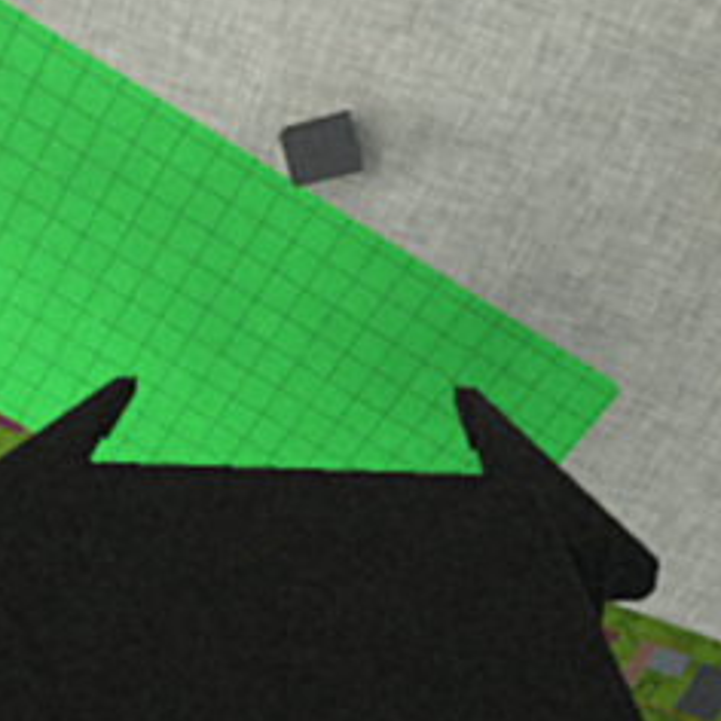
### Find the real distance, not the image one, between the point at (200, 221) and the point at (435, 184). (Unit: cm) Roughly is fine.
13 centimetres.

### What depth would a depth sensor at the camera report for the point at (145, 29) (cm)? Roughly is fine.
29 centimetres.

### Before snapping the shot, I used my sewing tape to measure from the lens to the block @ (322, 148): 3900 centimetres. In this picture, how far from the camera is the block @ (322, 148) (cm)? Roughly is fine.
It looks closer to 29 centimetres, so I'd double-check that 3900 centimetres.

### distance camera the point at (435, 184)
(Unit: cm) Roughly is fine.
33 centimetres.

